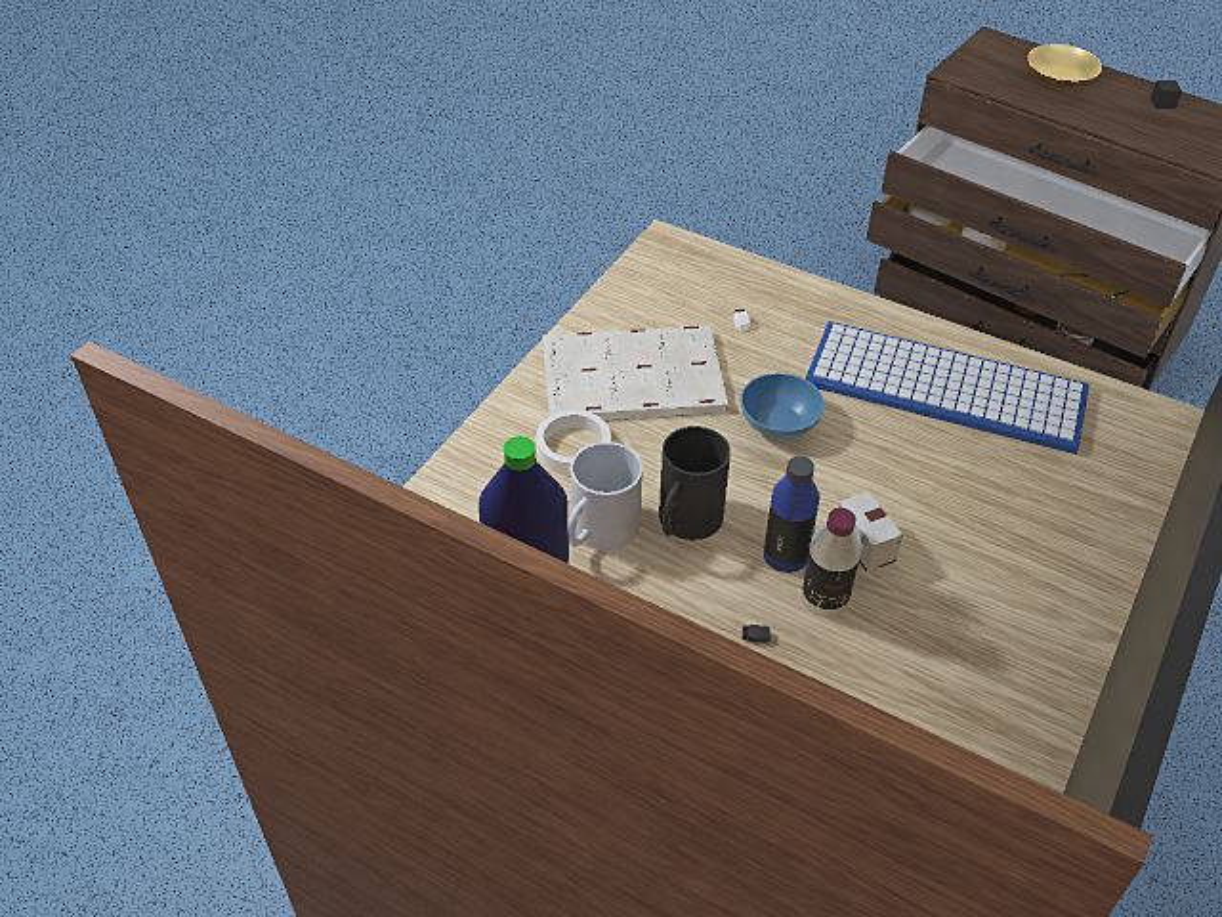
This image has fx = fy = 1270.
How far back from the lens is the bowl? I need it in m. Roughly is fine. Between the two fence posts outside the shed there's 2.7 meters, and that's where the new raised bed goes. 1.7
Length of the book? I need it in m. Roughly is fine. 0.2
